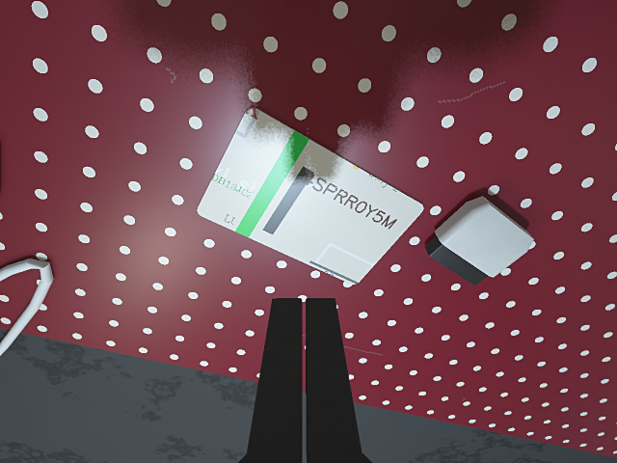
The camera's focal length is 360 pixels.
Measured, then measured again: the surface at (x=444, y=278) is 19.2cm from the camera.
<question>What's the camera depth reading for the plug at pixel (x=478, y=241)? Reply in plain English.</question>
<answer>The camera is 16.6cm from the plug at pixel (x=478, y=241).</answer>
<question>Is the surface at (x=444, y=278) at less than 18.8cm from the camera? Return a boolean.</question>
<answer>false</answer>
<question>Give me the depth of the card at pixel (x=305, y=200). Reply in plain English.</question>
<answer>The camera is 16.2cm from the card at pixel (x=305, y=200).</answer>
